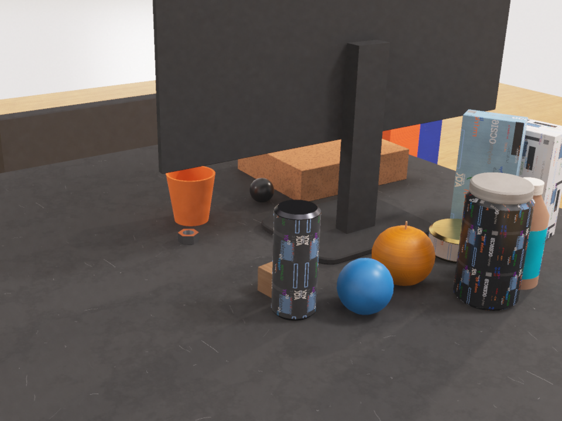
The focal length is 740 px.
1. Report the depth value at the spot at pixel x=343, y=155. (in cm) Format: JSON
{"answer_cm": 104}
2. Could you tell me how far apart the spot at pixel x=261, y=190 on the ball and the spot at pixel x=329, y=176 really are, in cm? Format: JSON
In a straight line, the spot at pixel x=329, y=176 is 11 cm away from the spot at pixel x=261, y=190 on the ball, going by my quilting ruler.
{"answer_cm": 11}
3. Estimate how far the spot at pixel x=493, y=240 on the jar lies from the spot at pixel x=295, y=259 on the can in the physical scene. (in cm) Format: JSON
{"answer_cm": 21}
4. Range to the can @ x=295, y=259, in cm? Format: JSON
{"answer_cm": 76}
